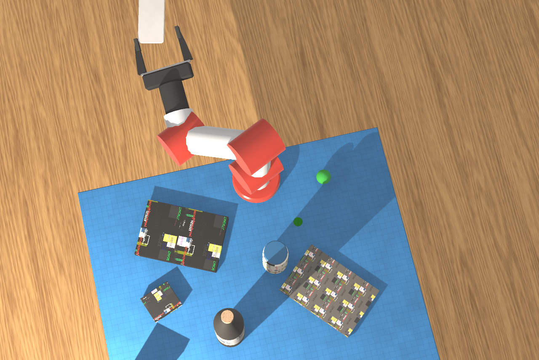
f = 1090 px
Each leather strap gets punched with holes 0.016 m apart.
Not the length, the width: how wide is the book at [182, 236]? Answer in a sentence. In reality, the book at [182, 236] is 0.16 m wide.
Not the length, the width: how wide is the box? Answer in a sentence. The span of the box from edge to edge is 0.08 m.
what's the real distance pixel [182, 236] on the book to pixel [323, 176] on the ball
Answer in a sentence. A string stretched from pixel [182, 236] on the book to pixel [323, 176] on the ball would measure 0.42 m.
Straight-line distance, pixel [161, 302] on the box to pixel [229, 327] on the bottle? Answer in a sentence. Taking depth into account, pixel [161, 302] on the box and pixel [229, 327] on the bottle are 0.29 m apart.
